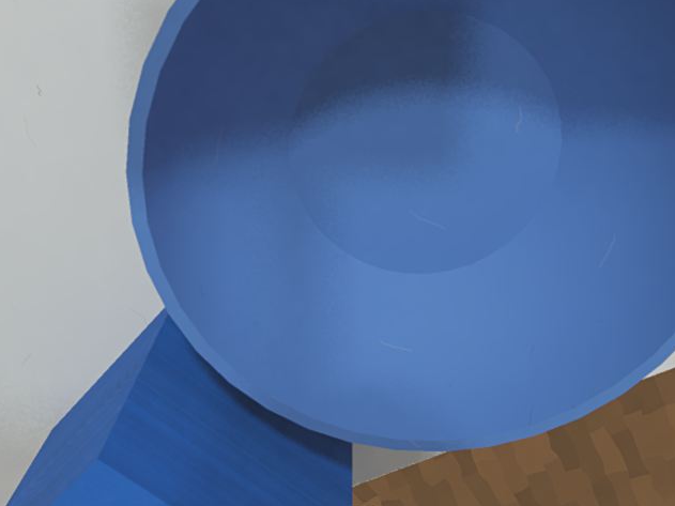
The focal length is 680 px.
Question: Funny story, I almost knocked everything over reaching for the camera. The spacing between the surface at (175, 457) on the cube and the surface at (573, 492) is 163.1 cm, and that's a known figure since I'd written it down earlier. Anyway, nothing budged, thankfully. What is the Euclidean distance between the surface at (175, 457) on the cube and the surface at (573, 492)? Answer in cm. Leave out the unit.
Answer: 163.1

